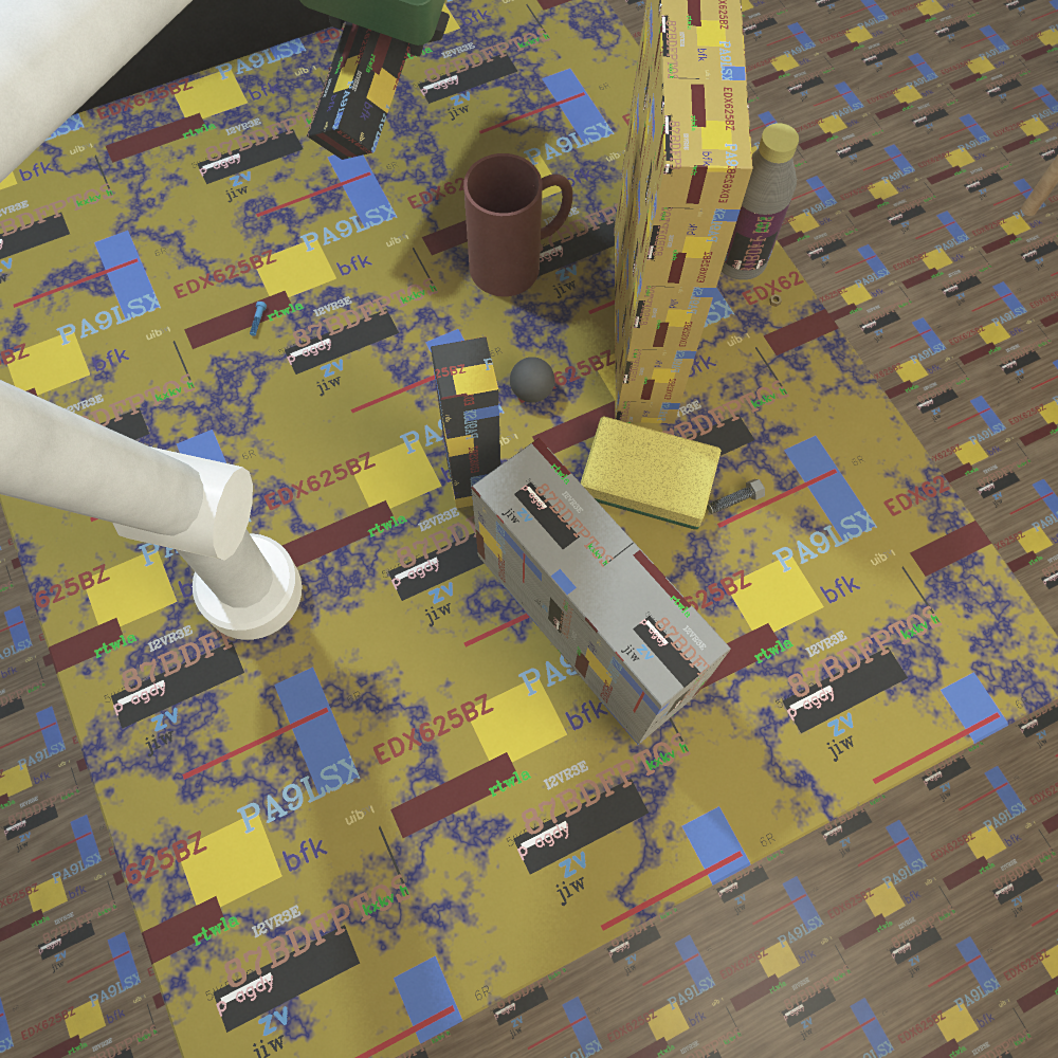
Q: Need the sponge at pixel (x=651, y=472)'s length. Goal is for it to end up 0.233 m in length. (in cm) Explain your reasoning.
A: Distance: about 85.7 cm
Endpoints: (589, 456), (710, 489)
Apparent span = sqrt((710 - 589)^2 + (489 - 456)^2) = 125 px
Focal length: about 1010 px
True span = distance * apparent span / focal length = 85.7 * 125 / 1010 = 10.6 cm
